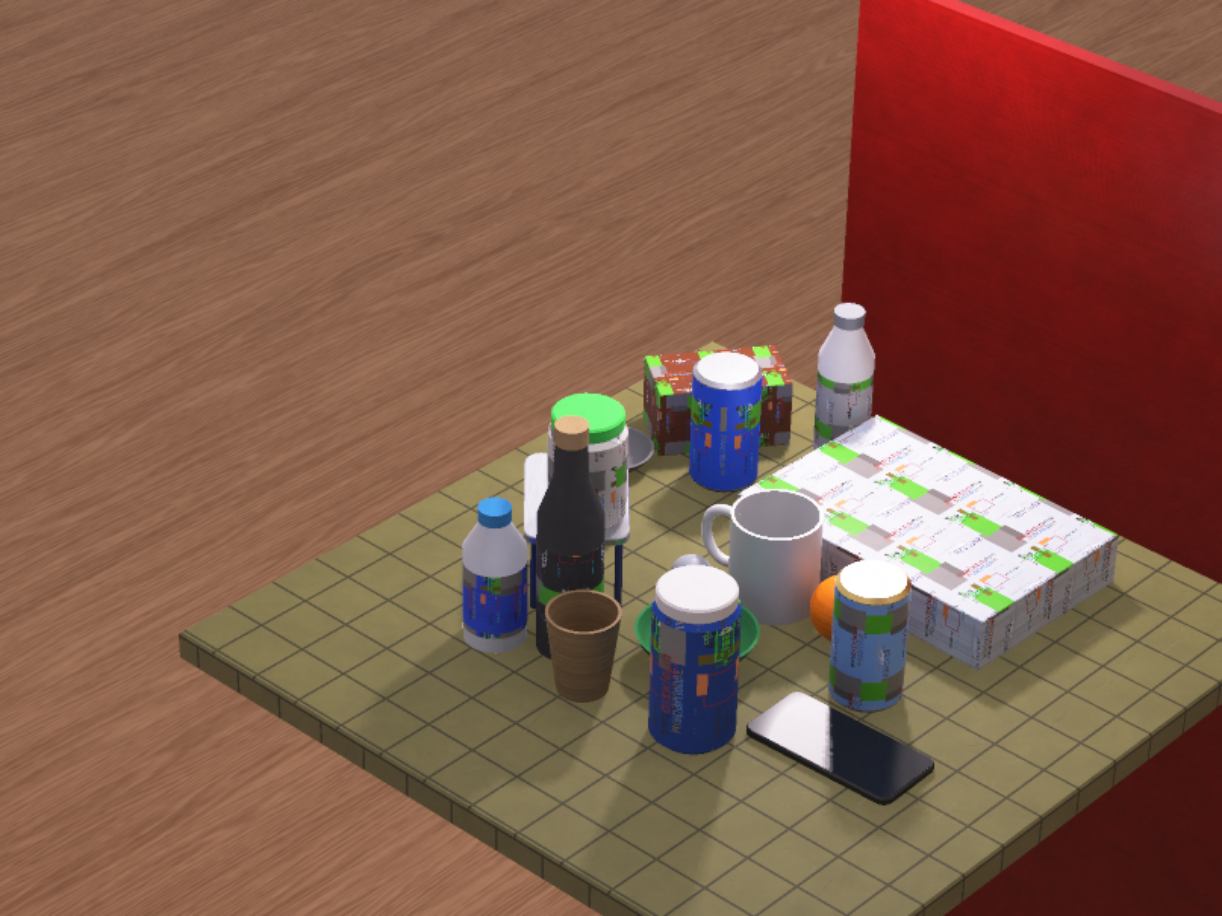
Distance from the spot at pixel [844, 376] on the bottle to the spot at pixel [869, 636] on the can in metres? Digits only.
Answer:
0.4
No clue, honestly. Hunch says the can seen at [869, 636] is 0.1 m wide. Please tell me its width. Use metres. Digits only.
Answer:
0.06
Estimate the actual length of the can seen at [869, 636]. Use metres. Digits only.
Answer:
0.13
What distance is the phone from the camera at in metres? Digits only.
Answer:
2.91
